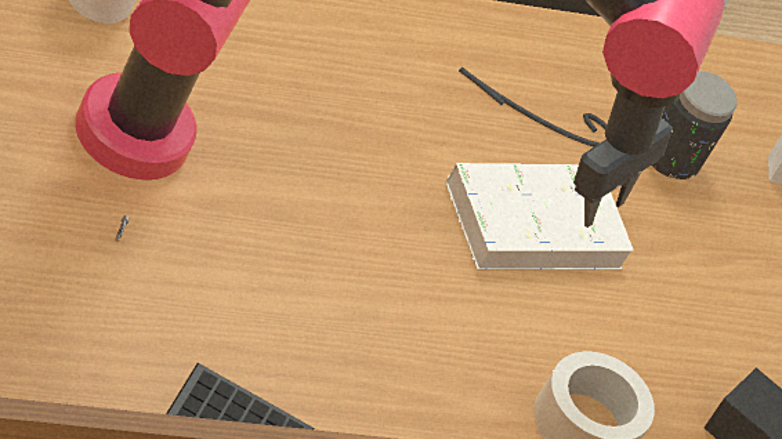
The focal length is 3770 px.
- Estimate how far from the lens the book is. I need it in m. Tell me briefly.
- It's about 3.92 meters away.
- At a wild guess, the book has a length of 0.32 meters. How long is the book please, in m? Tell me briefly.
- My estimate is 0.18 meters.
